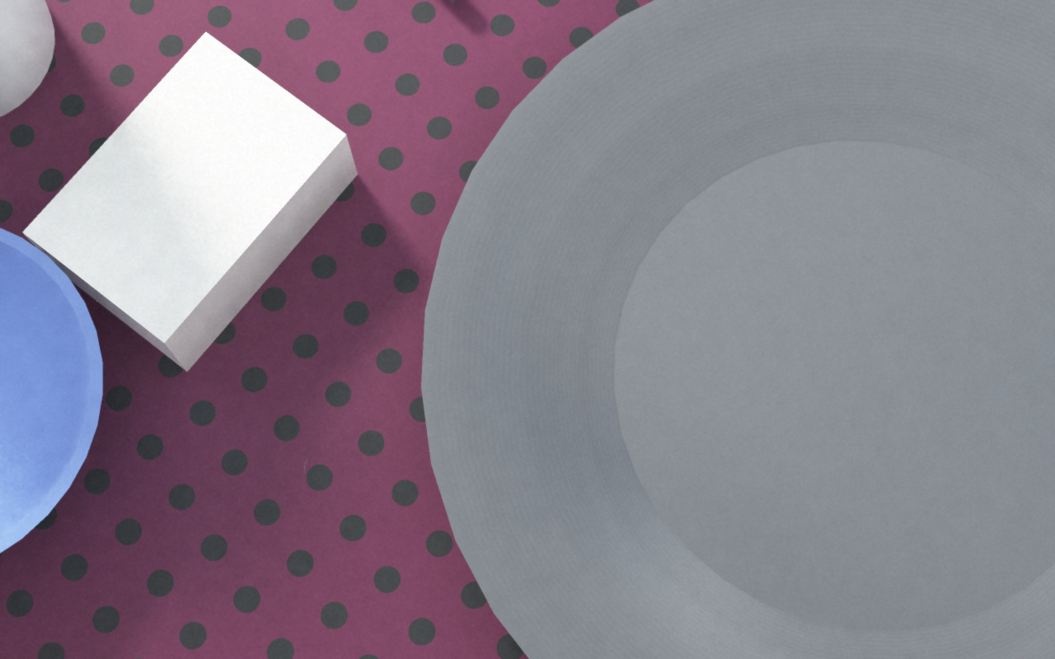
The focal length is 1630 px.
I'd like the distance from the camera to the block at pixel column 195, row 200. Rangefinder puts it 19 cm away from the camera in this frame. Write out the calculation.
Distance from the camera ≈ 19.0 cm, as given
No estimate is needed, so the answer is 19.0 cm.
